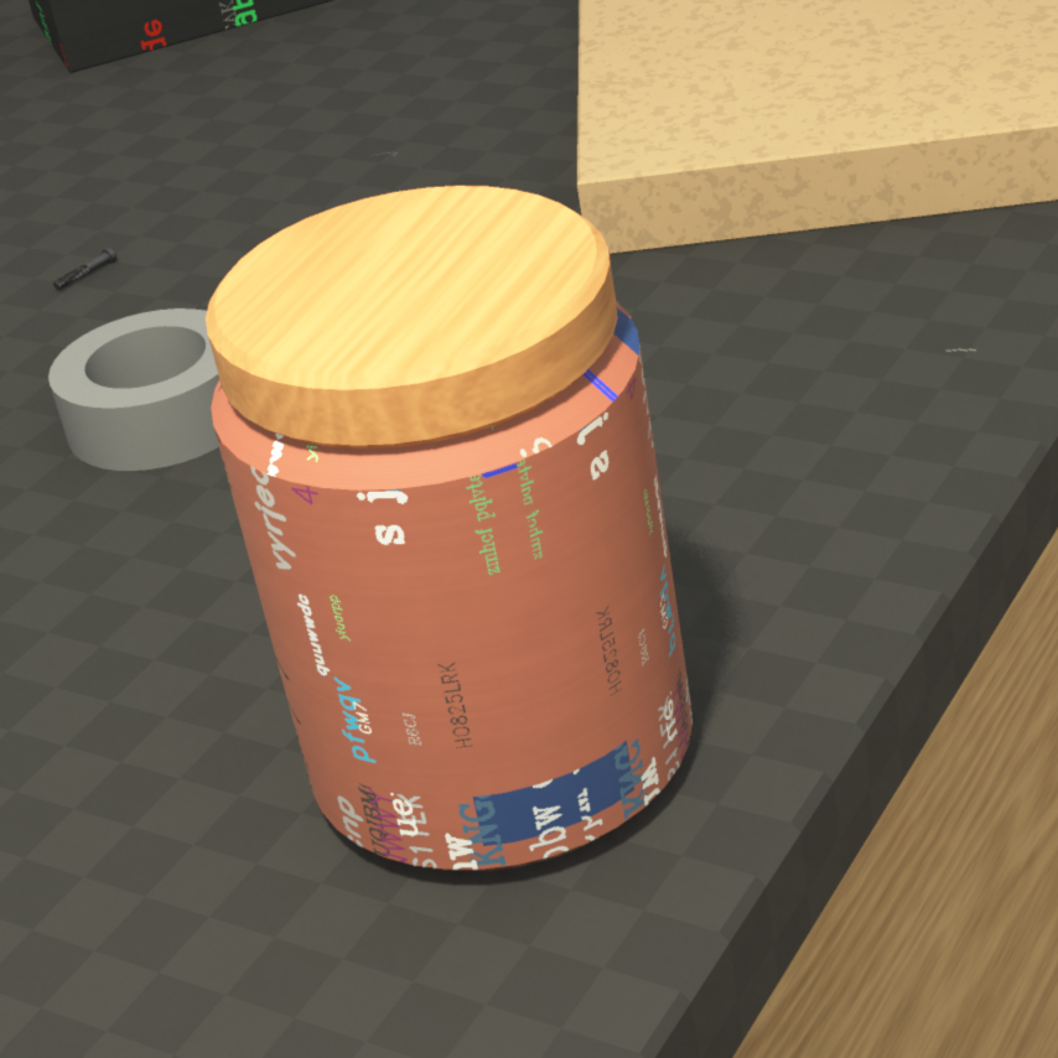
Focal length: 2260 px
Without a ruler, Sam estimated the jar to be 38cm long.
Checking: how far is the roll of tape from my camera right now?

57.1cm.

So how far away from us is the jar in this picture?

38.6cm.

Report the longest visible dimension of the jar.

12.9cm.

